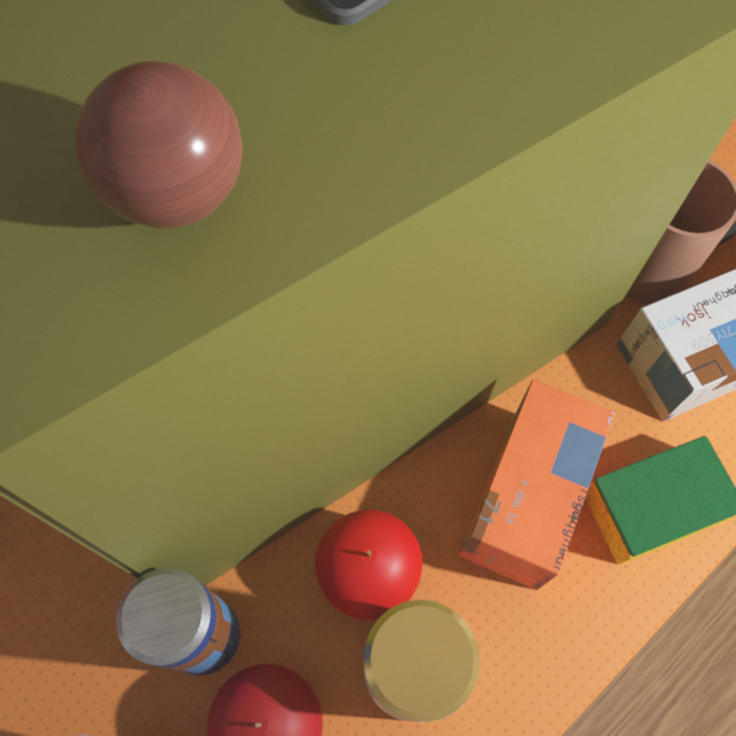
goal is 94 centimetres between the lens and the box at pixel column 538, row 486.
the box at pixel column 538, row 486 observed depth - 57 centimetres
